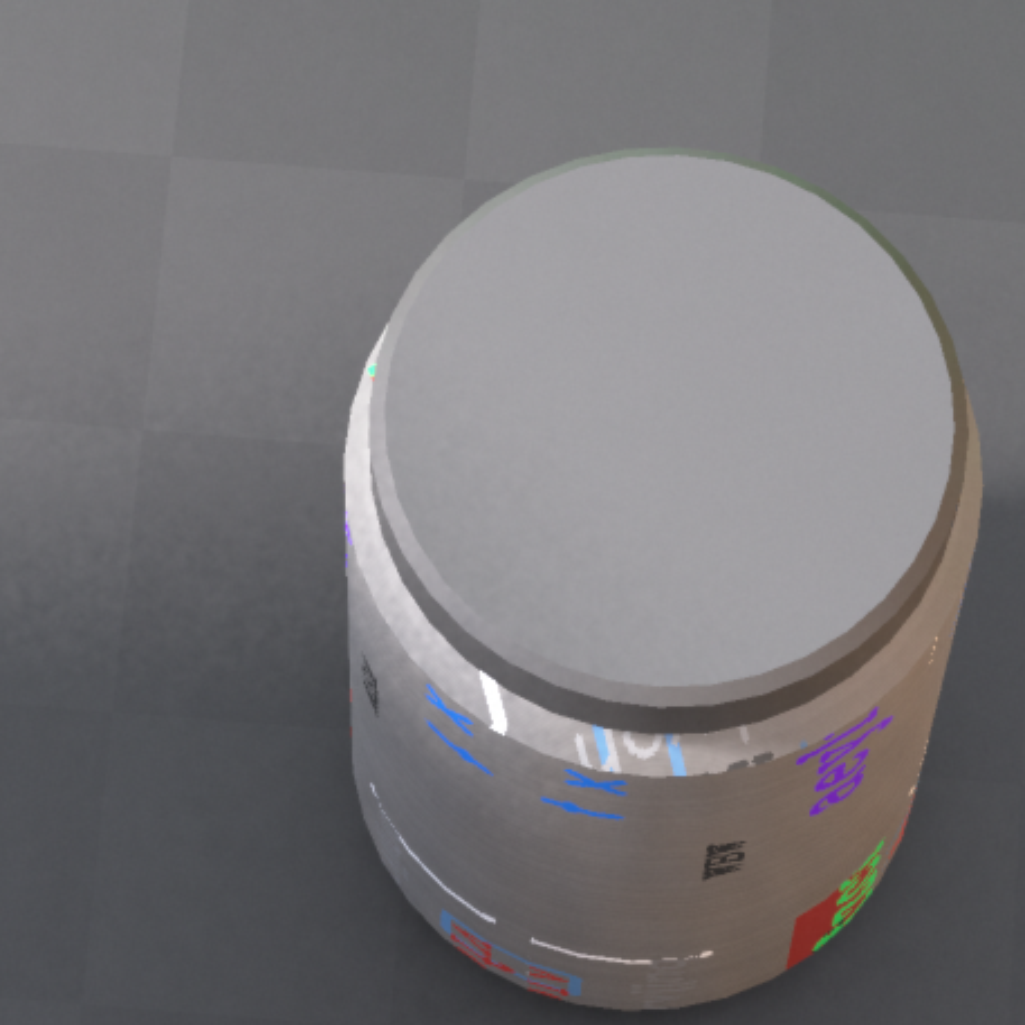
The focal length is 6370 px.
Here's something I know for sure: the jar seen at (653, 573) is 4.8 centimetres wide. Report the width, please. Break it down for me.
Actual size ≈ 4.8 cm, as given
Answer: 4.8 cm
